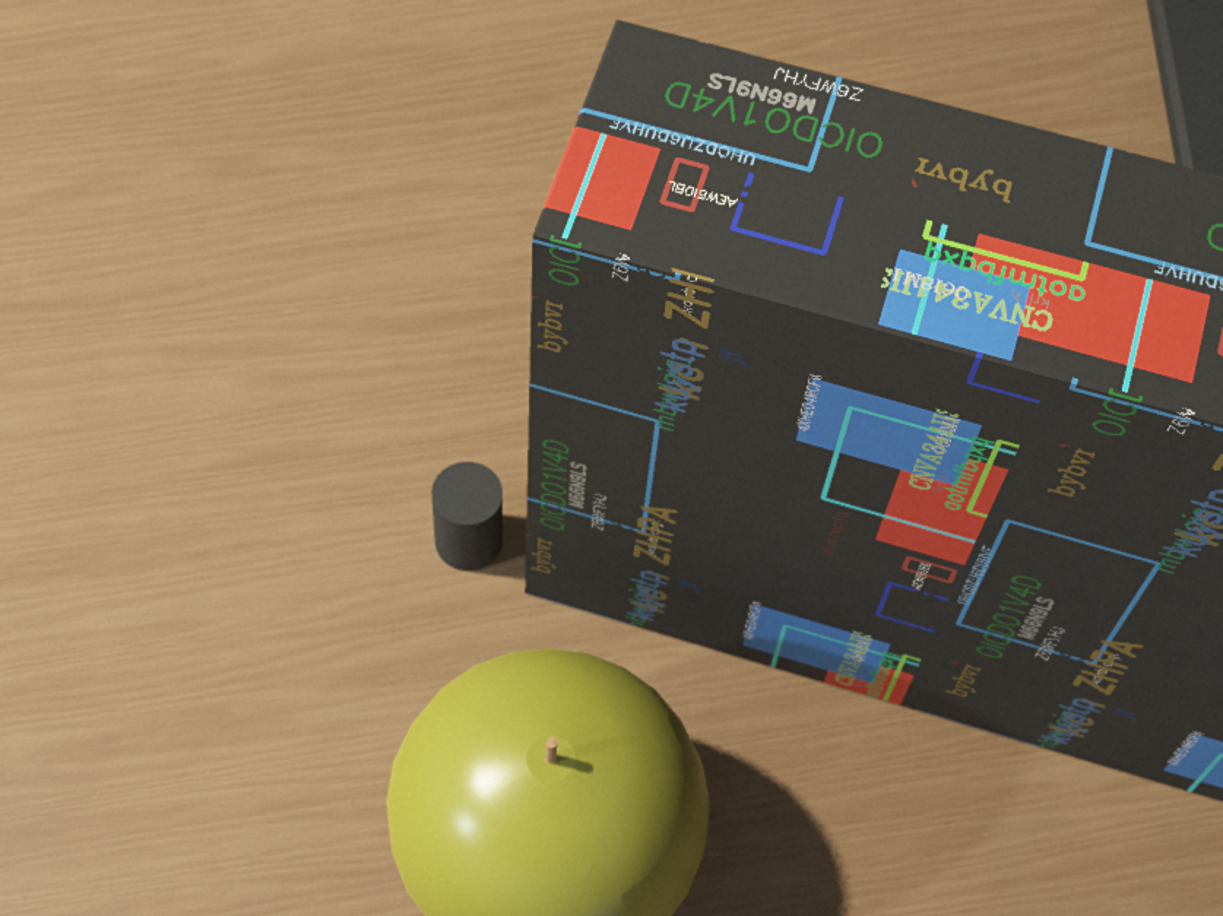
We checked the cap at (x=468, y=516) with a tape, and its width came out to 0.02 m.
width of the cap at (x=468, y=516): 0.02 m
